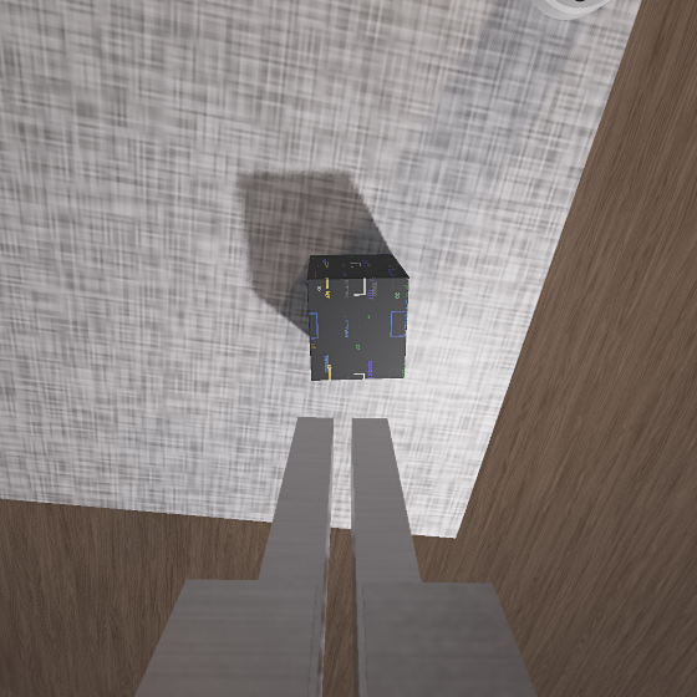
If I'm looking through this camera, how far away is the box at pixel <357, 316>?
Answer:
Measured from the camera, the box at pixel <357, 316> is 37.2 centimeters away.
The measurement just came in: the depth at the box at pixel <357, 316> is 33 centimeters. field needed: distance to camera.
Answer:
The distance between the lens and the box at pixel <357, 316> is 33 centimeters.
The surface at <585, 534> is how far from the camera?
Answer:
Relative to the camera, the surface at <585, 534> sits at a depth of 139.5 centimeters.
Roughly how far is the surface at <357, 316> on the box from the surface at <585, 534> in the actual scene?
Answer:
The 3D distance between the surface at <357, 316> on the box and the surface at <585, 534> comes to 144.5 centimeters.
